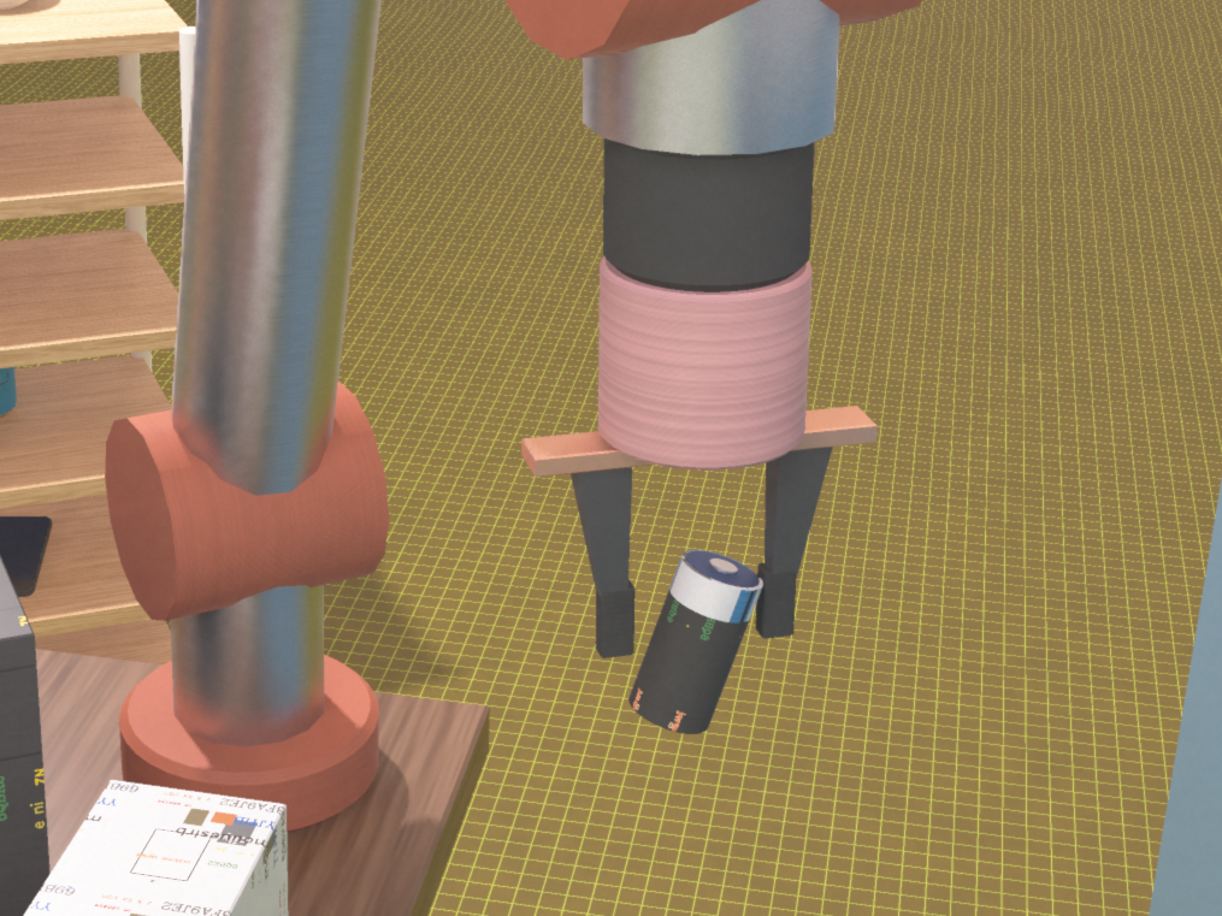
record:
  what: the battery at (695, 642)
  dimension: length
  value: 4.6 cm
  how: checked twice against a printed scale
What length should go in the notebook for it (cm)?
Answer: The span of the battery at (695, 642) along its longest direction is 4.6 cm.
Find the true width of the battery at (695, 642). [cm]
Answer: Measured across, the battery at (695, 642) comes to 2.2 cm.
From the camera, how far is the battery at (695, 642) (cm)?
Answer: The distance between the lens and the battery at (695, 642) is 59.5 cm.
